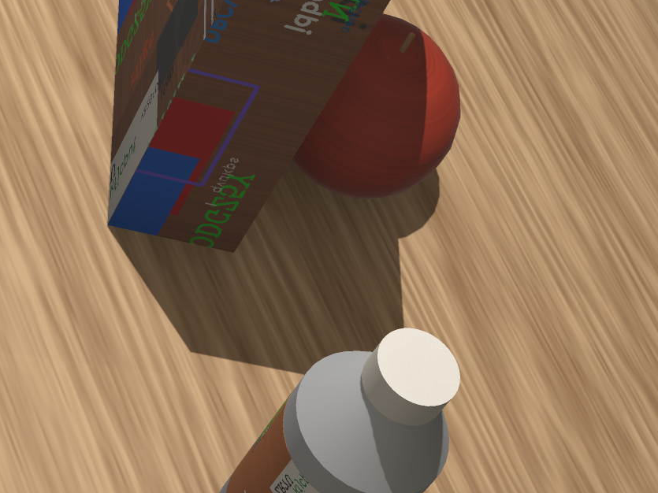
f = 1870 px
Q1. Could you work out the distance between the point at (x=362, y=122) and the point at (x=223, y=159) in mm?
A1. Just about 69 millimetres.

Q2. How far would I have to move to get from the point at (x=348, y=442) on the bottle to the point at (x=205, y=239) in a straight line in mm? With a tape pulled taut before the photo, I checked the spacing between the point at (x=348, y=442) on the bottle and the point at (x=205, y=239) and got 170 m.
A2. I think there's been a mix-up: it looks like 170 millimetres, not 170 m.

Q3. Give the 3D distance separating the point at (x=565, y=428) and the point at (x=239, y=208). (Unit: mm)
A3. My estimate is 169 millimetres.

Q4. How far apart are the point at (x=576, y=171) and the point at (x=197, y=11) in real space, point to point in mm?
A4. I get 263 millimetres.

